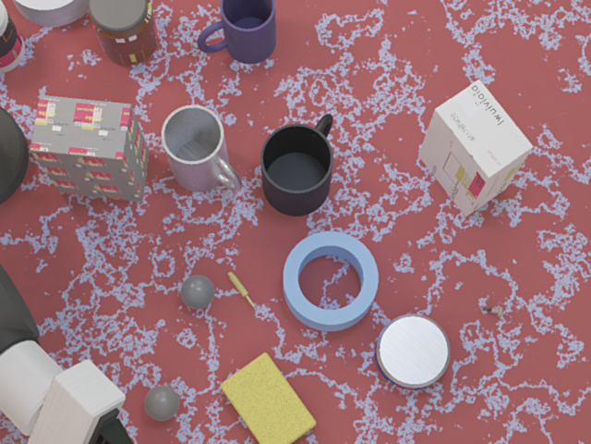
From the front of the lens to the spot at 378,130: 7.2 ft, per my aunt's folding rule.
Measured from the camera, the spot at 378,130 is 7.2 ft away.
